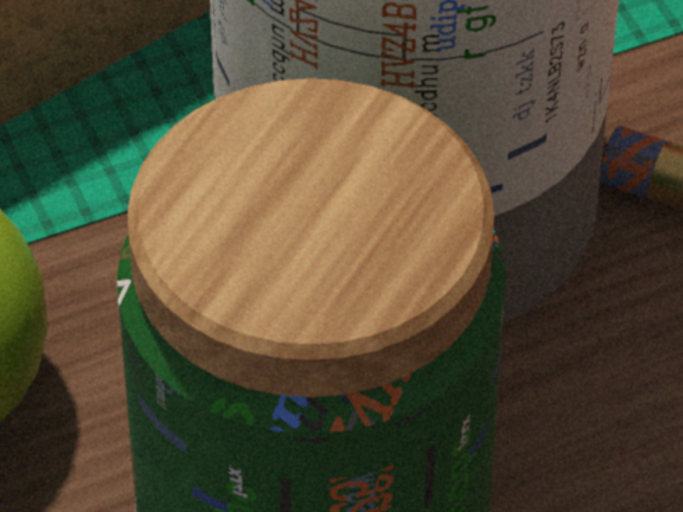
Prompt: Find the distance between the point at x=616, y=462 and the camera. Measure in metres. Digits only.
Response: 0.683

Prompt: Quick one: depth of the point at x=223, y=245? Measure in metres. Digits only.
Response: 0.569

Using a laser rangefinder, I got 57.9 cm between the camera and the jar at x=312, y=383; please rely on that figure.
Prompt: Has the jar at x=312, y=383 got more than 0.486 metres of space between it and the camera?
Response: Yep

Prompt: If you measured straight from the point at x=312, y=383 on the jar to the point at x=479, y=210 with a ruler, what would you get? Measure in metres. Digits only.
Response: 0.047

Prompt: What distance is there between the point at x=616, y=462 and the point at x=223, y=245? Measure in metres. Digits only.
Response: 0.153

